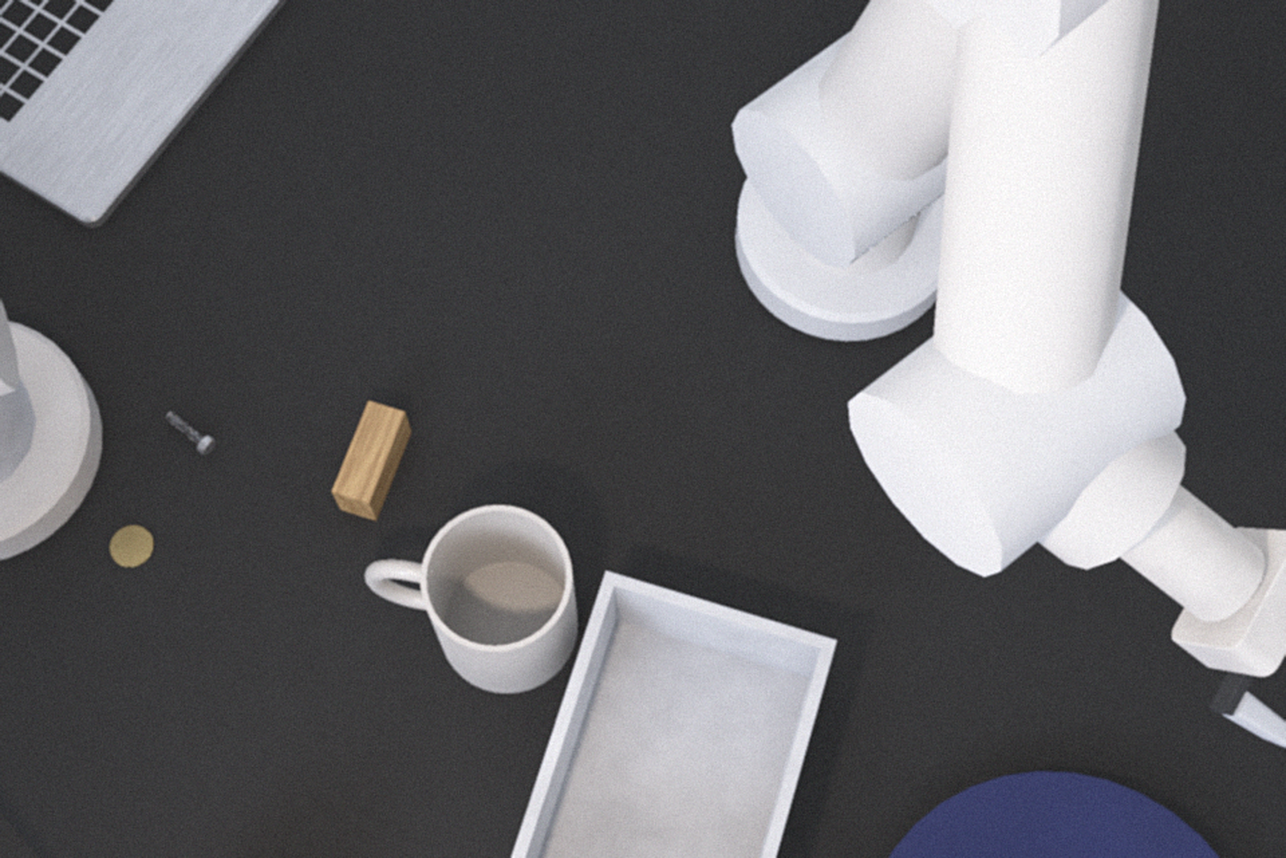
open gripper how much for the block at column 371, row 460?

2.9 cm

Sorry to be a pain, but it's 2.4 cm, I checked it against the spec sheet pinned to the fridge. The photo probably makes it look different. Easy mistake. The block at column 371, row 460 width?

2.4 cm

